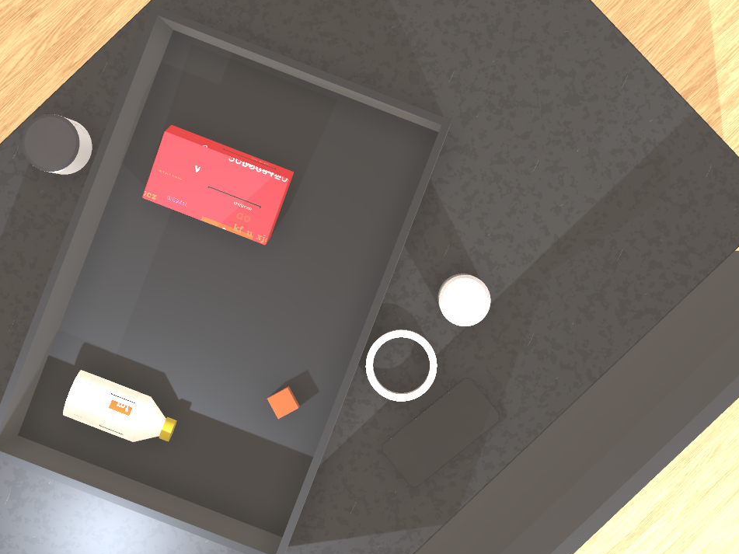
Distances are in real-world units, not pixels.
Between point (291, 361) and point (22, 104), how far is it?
~1.17 m
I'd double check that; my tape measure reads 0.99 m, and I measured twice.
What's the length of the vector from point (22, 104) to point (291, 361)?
0.99 m
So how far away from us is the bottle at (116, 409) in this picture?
~2.25 m
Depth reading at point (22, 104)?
~3.1 m
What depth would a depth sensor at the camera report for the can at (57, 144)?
~2.21 m
